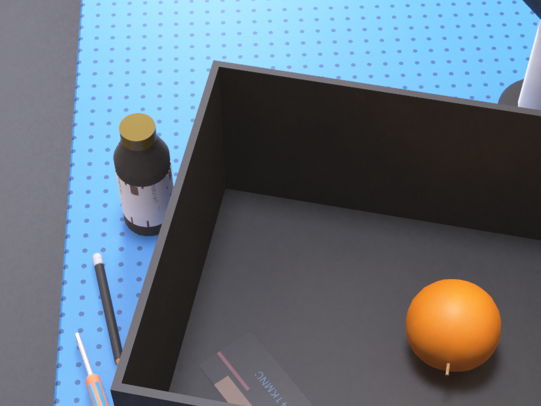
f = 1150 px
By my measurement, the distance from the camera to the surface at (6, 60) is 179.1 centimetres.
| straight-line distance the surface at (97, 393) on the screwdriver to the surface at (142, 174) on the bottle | 16.1 centimetres. |
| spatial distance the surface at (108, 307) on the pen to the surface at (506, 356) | 29.8 centimetres. |
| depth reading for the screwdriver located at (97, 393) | 81.7 centimetres. |
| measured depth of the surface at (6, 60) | 179.1 centimetres. |
